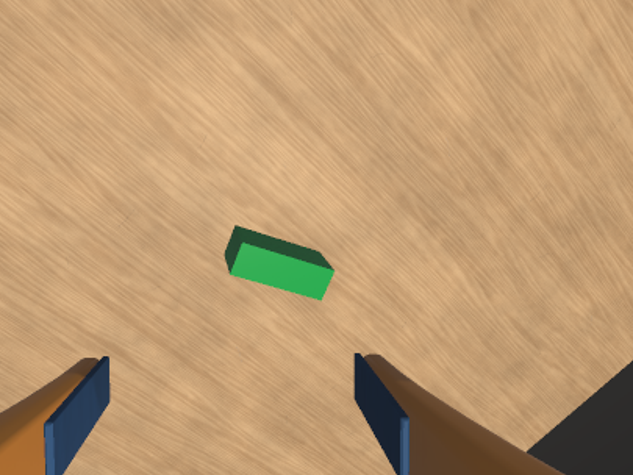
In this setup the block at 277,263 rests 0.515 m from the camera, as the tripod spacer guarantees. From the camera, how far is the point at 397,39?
That's 0.532 m.
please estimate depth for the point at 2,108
That's 0.435 m.
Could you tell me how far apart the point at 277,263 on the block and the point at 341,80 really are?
It comes to 0.212 m.
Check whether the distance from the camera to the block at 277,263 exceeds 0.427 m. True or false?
true
